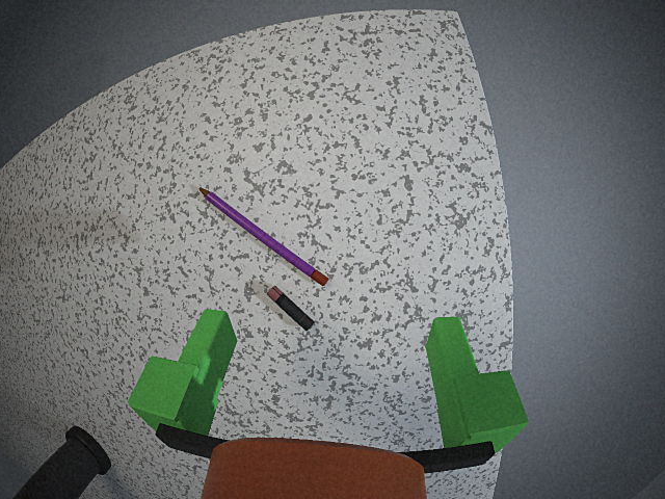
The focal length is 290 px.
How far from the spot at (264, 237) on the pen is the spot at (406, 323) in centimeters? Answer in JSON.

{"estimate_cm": 13.6}

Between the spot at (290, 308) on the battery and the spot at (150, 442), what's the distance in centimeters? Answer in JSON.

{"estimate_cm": 28.6}

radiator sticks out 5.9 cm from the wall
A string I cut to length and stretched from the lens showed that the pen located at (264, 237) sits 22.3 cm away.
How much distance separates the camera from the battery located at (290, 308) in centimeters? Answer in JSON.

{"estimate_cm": 22.6}

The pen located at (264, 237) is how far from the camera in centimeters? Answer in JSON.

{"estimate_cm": 22.3}

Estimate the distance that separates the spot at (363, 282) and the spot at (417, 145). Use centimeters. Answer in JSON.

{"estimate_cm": 11.9}

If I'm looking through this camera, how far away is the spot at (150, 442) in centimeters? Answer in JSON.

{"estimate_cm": 26.5}

